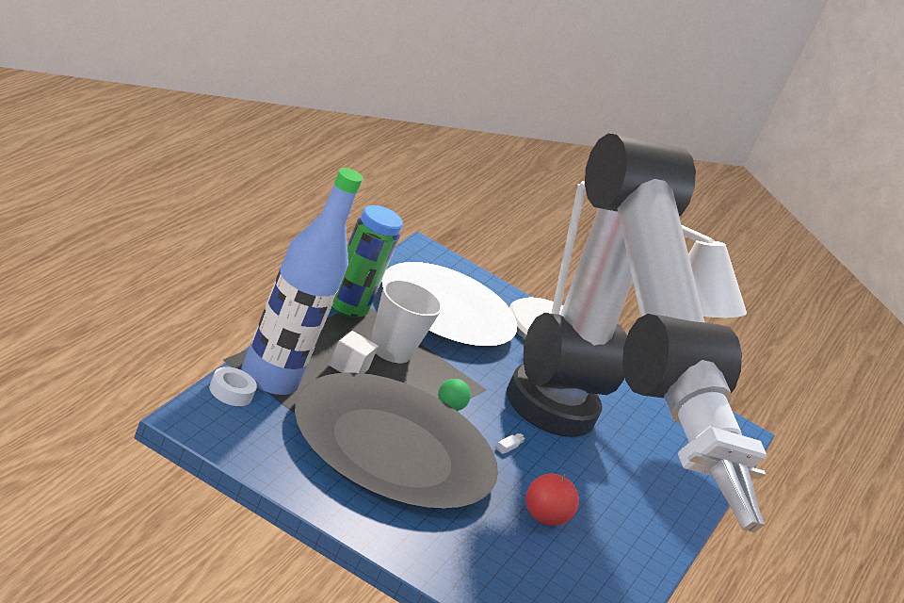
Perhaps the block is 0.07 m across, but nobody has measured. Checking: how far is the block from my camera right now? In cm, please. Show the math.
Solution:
Actual span: about 4.9 cm
Edge pixels: (336, 347), (371, 362)
Span in pixels = sqrt((371 - 336)^2 + (362 - 347)^2) = 38 px
Focal length: about 1920 px
Distance from the camera = focal length * actual span / span in pixels = 1920 * 4.9 / 38 = 247.6 cm
